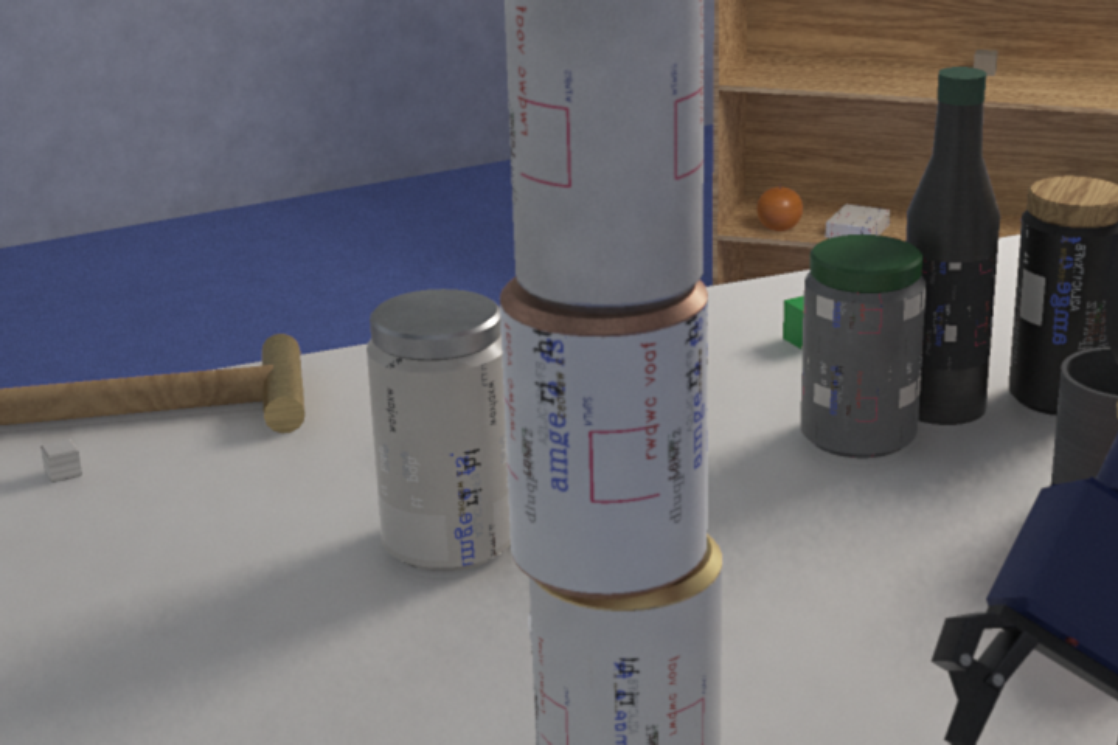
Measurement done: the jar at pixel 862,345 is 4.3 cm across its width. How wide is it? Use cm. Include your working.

True size ≈ 4.3 cm (your figure)
Answer: 4.3 cm
